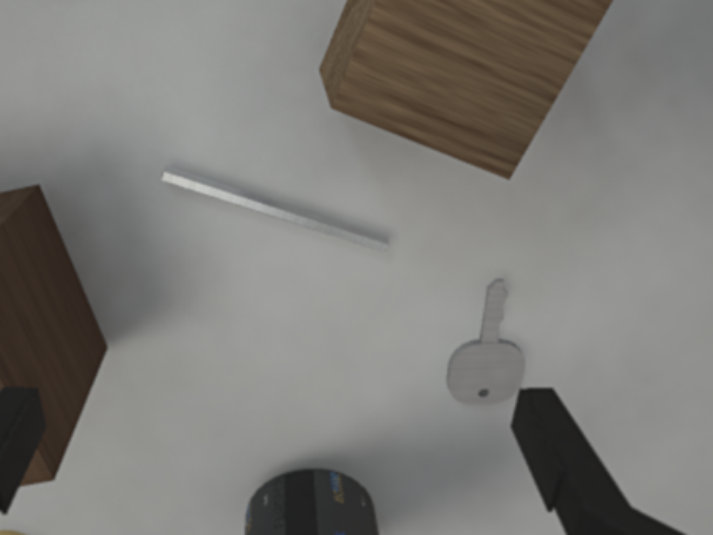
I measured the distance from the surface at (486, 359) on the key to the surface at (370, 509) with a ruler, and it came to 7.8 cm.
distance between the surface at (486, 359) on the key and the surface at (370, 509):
7.8 cm
